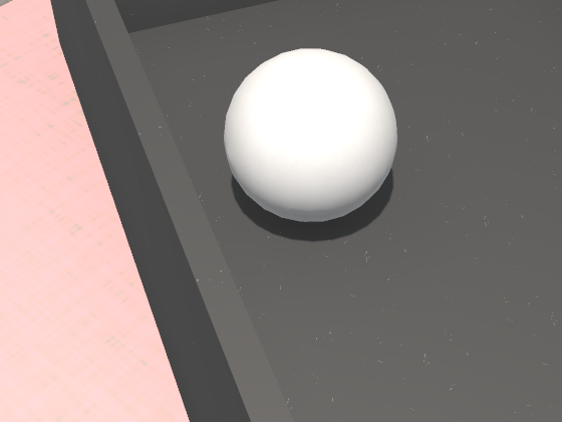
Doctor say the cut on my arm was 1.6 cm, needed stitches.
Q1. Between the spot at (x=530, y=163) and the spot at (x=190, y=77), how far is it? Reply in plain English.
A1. Around 15.9 cm, point to point.

